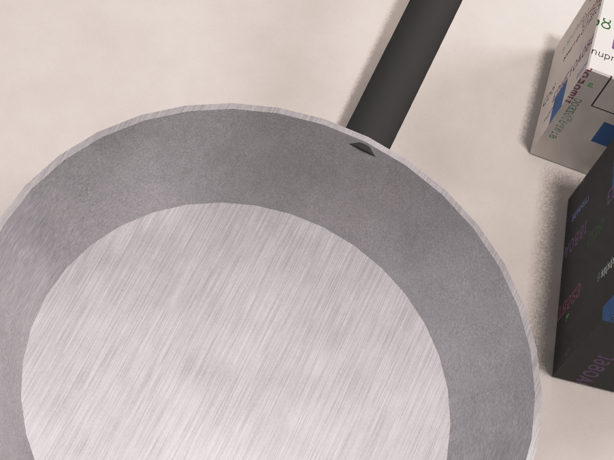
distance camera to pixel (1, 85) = 782 millimetres.
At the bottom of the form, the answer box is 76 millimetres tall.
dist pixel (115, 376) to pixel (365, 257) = 130 millimetres.
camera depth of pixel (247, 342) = 745 millimetres.
